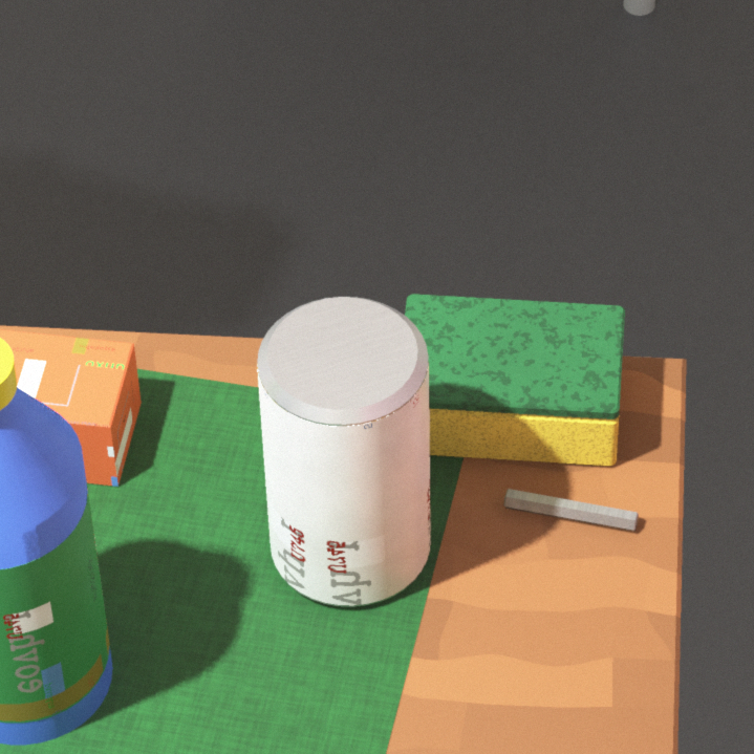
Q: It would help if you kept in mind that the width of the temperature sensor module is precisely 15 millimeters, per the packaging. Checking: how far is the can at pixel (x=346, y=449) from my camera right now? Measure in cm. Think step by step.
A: Actual size ~ 6.5 cm
Endpoints: (263, 453), (429, 450)
Size in the image = sqrt((429 - 263)**2 + (453 - 450)**2) = 166 px
Focal length ~ 3080 px
Depth = focal length * actual size / size in the image = 3080 * 6.5 / 166 = 120.6 cm
